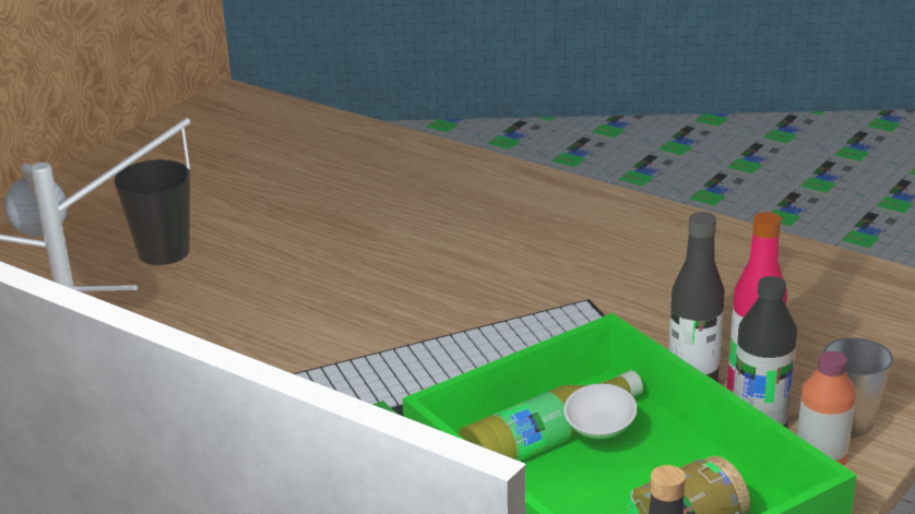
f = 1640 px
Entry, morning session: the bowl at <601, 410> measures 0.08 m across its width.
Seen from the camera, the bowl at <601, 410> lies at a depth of 1.88 m.
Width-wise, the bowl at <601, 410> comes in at 0.08 m.
